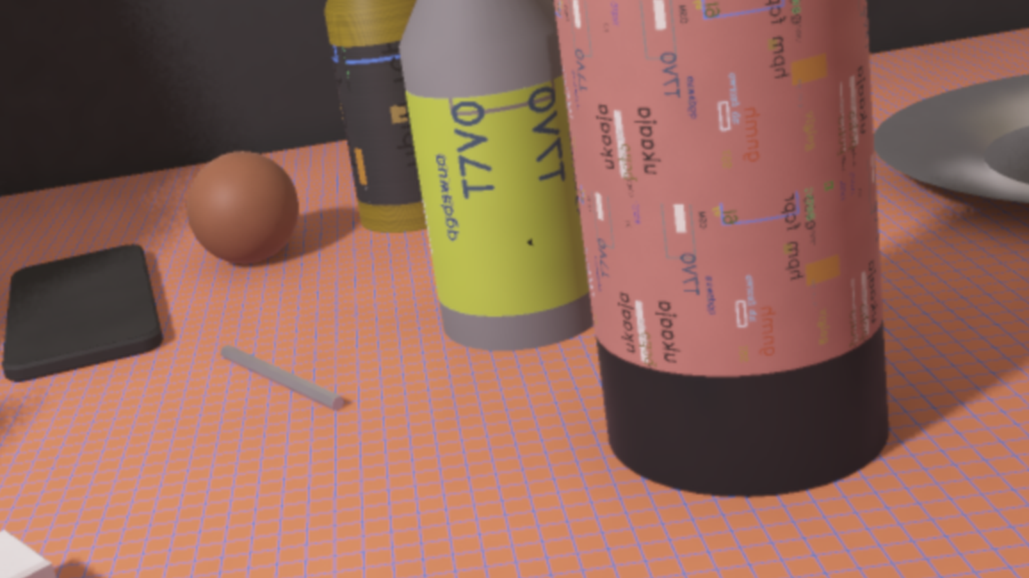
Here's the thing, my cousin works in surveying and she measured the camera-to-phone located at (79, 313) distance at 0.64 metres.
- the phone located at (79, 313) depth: 0.64 metres.
